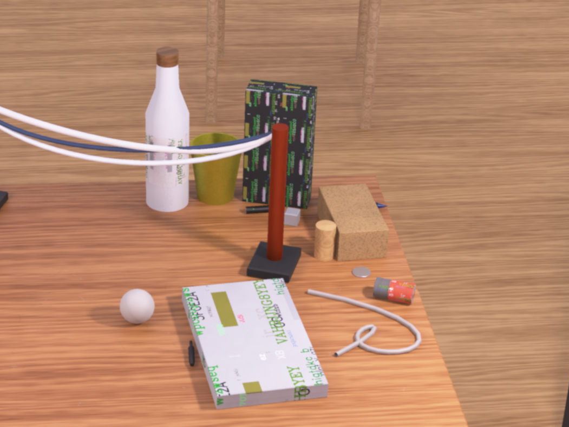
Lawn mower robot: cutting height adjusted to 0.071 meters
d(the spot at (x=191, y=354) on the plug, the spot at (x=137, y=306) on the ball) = 0.1 meters
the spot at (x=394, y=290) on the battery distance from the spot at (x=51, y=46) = 2.31 meters
